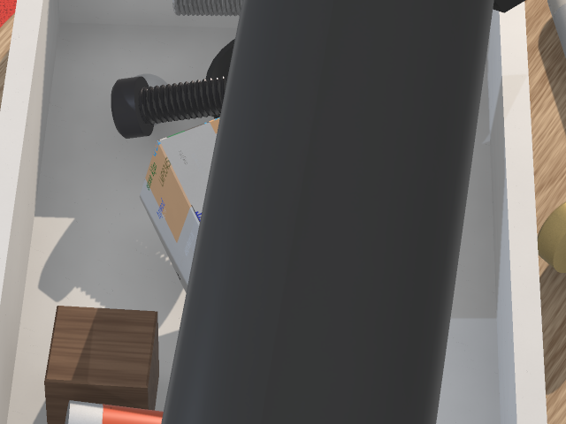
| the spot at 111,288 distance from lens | 131 cm |
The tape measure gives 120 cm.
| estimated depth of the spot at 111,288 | 120 cm |
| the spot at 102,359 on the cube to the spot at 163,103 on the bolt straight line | 16.5 cm |
